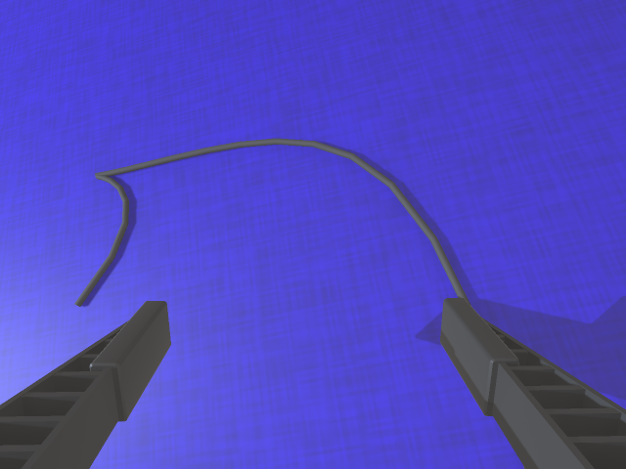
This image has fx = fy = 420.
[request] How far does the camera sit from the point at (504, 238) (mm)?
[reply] The scene depth at the point at (504, 238) is 180 mm.
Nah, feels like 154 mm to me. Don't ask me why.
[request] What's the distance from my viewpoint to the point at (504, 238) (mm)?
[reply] The scene depth at the point at (504, 238) is 180 mm.
